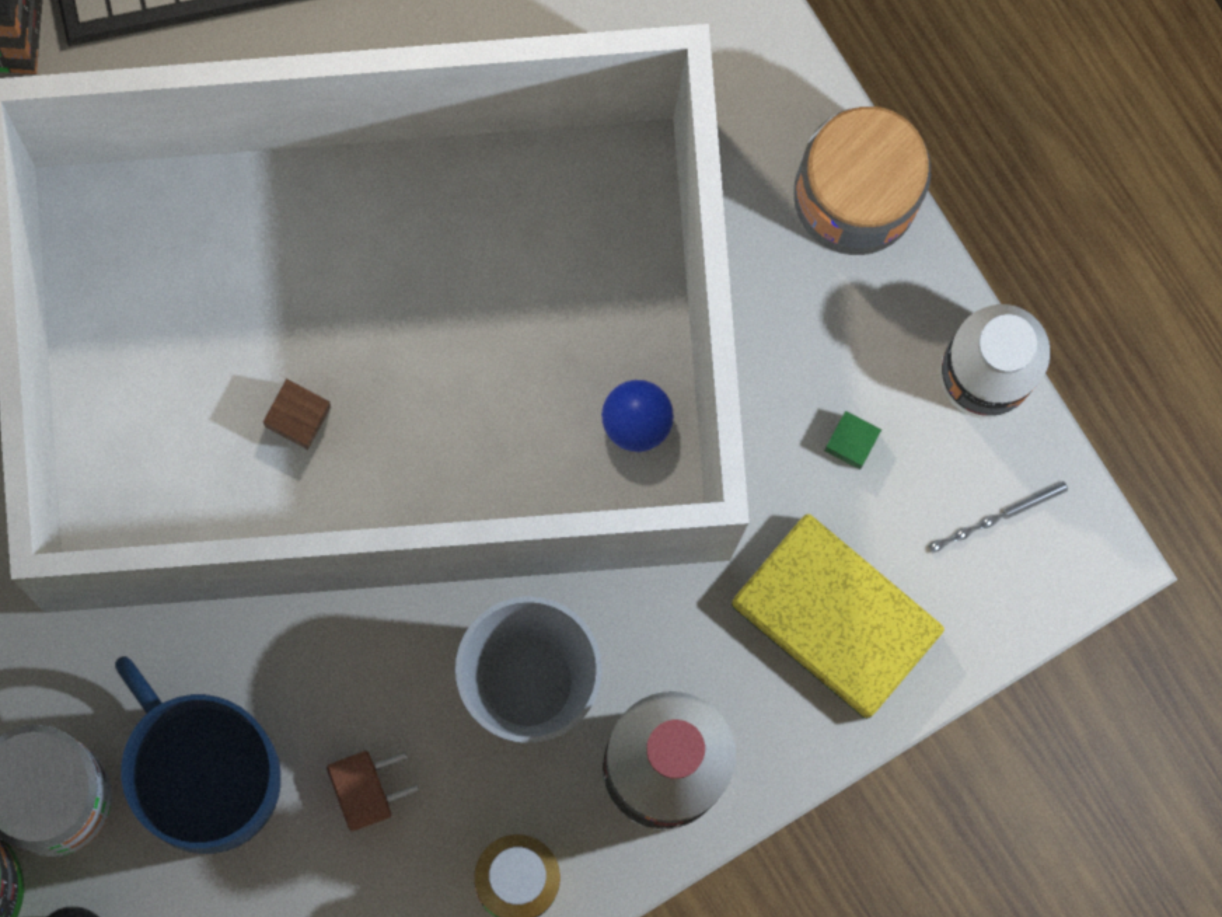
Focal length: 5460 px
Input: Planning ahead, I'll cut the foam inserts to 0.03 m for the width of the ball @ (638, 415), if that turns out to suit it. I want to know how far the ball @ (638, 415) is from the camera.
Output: 2.99 m
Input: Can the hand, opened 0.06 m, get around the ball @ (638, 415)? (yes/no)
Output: Yes
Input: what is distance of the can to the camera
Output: 2.9 m
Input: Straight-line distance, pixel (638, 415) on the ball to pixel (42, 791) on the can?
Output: 0.39 m
